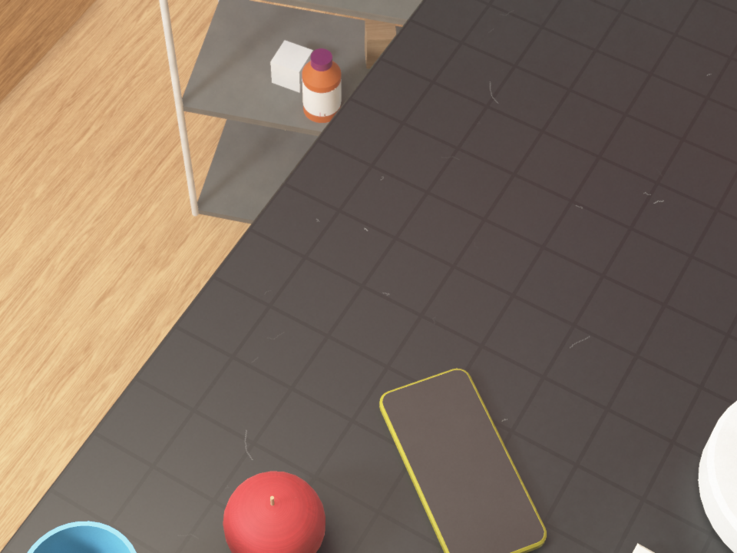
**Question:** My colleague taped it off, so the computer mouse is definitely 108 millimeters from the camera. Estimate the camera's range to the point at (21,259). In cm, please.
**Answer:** About 216.9 centimeters from the camera.

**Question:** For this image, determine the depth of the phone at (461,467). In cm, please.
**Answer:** Somewhere near 99.1 centimeters.

